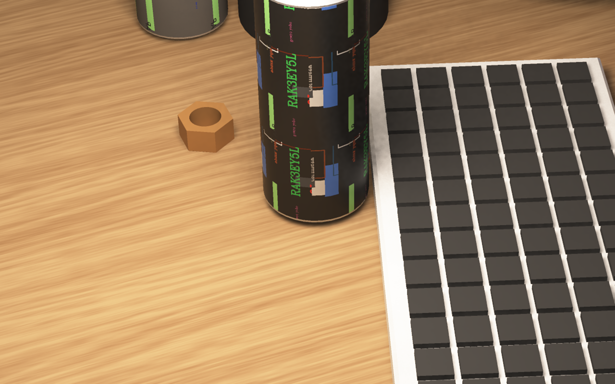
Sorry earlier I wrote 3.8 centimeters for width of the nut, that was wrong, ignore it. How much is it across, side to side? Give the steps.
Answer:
Depth: about 81.1 cm
Edge pixels: (178, 126), (233, 126)
Apparent size = 233 - 178 = 55 px
Focal length: about 1550 px
Actual size = depth * apparent size / focal length = 81.1 * 55 / 1550 = 2.9 cm
